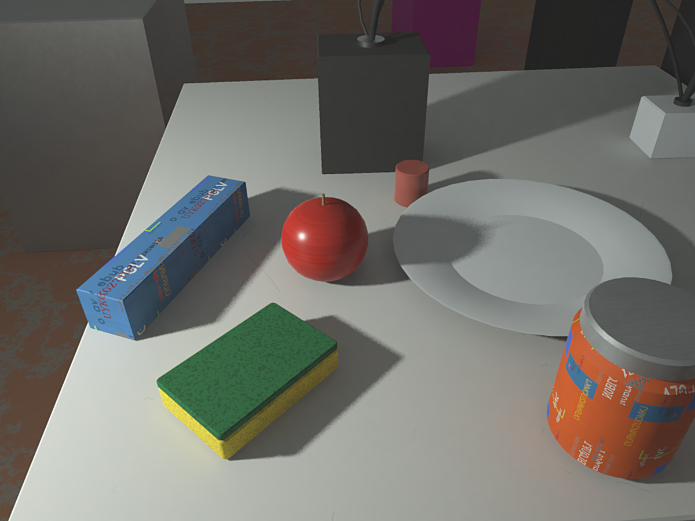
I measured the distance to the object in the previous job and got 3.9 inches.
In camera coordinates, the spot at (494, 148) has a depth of 28.2 inches.
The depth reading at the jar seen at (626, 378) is 12.1 inches.
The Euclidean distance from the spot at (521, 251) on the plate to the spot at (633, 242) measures 3.9 inches.
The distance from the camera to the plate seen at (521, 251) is 21.1 inches.
